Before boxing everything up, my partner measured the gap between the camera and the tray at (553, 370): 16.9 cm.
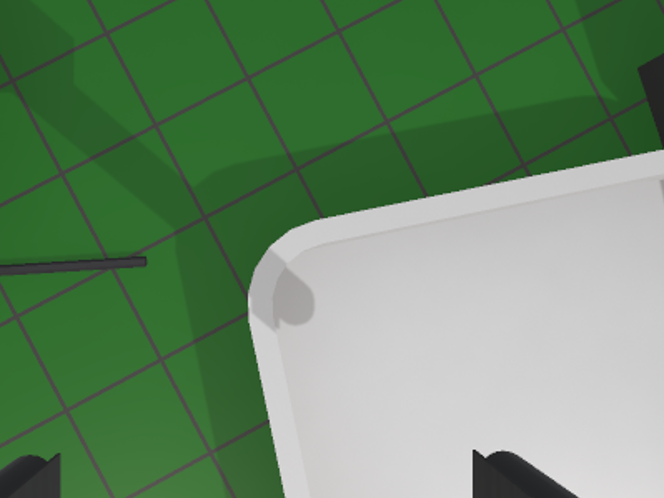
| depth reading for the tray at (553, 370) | 16.9 cm |
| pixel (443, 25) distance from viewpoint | 17.4 cm |
